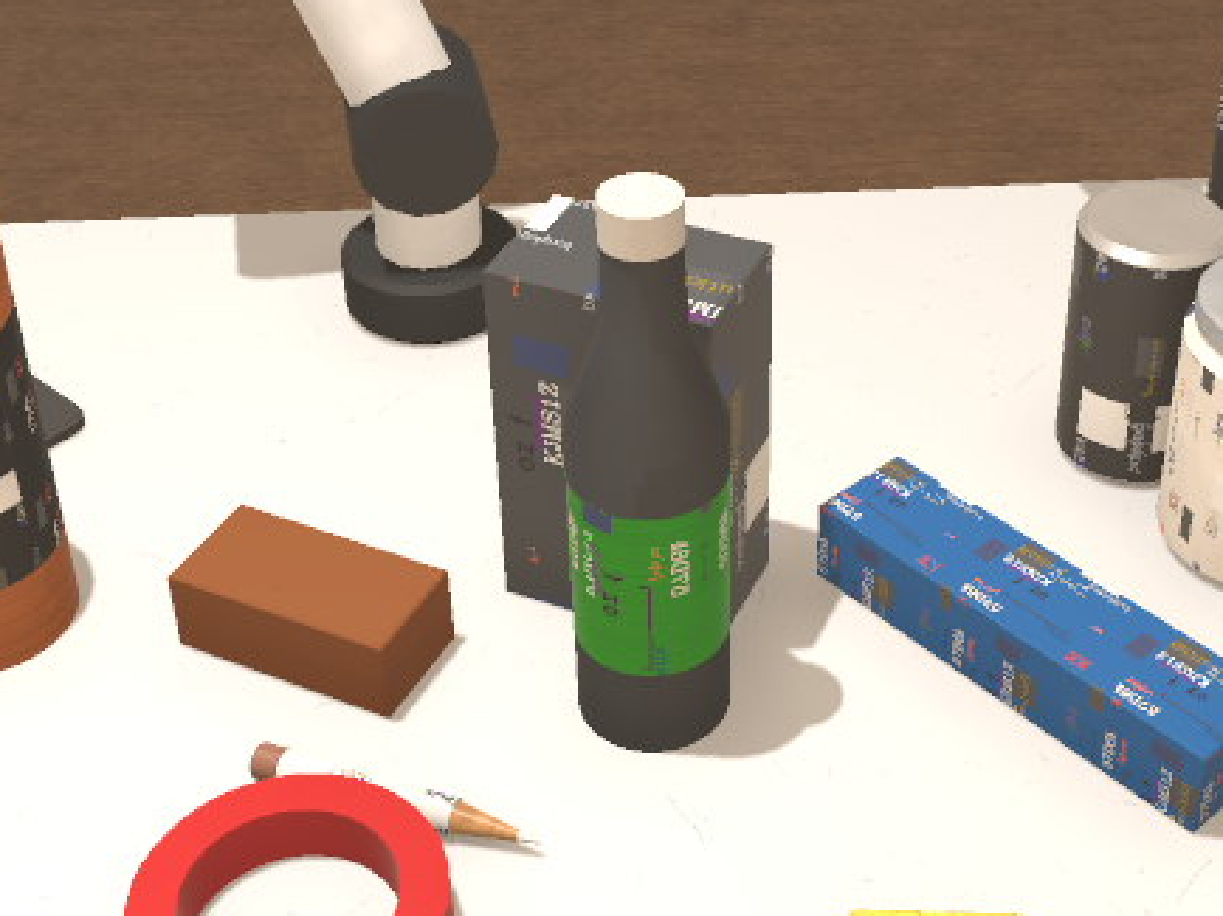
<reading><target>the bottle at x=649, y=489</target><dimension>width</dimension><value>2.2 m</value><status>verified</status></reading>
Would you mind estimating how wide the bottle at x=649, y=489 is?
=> It looks closer to 2.2 inches, so I'd double-check that 2.2 m.
